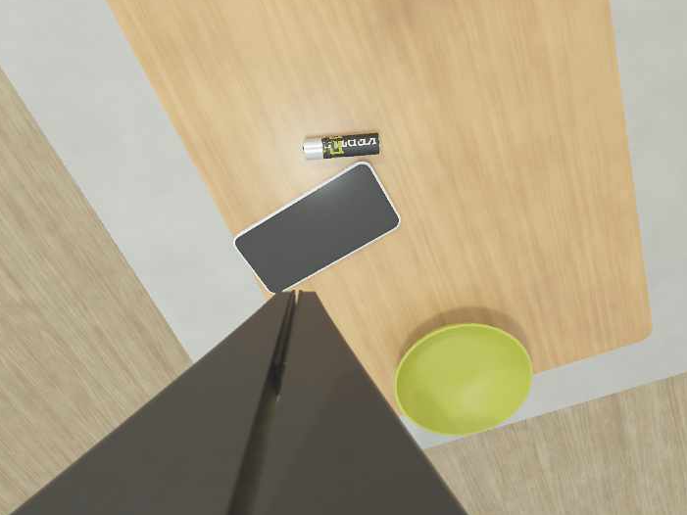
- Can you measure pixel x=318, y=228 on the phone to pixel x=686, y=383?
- 1791 millimeters
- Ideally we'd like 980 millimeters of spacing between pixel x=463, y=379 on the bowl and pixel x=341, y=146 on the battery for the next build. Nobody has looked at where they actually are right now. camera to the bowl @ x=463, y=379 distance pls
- 472 millimeters
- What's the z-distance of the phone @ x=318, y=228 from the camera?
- 398 millimeters
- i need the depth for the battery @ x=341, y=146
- 359 millimeters
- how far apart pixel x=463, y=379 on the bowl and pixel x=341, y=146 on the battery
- 292 millimeters
